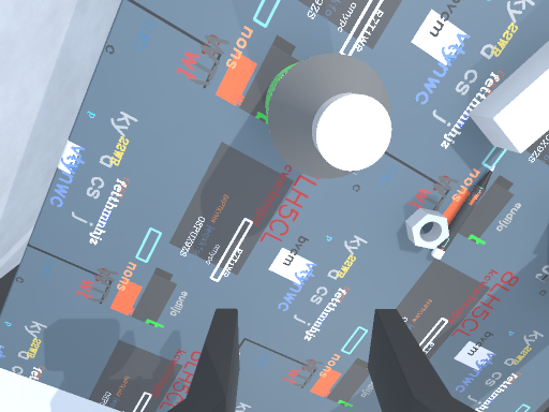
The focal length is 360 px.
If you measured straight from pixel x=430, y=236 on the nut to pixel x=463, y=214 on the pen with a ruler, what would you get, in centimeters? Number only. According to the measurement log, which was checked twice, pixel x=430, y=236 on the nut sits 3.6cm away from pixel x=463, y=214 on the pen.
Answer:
3.6
